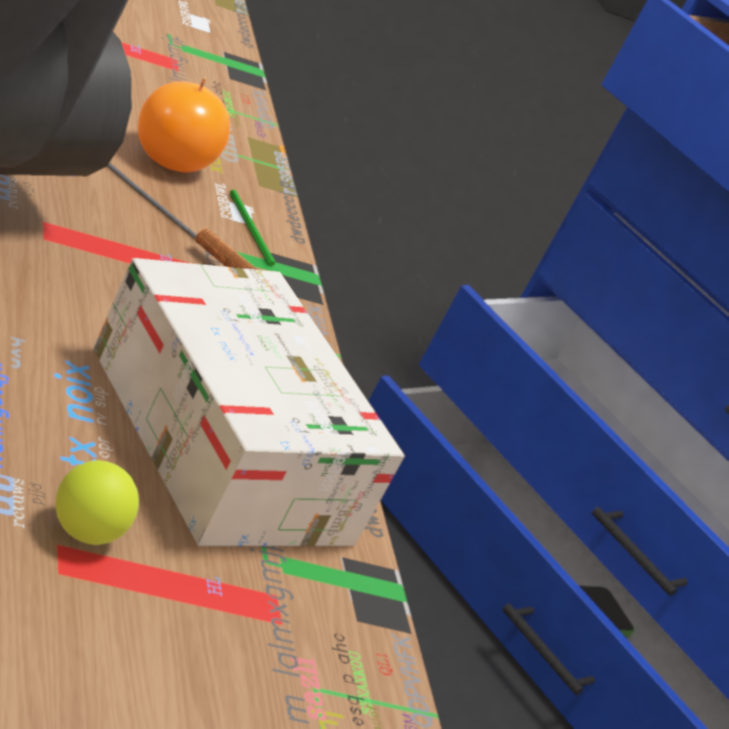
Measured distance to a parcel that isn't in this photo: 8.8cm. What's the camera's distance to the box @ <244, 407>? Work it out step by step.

Real size ≈ 18.5 cm
Endpoints: (137, 259), (332, 545)
Size in the image = √((332 - 137)² + (545 - 259)²) = 346 px
Focal length ≈ 1870 px
Depth = focal length · real size / size in the image = 1870 · 18.5 / 346 = 100.0 cm
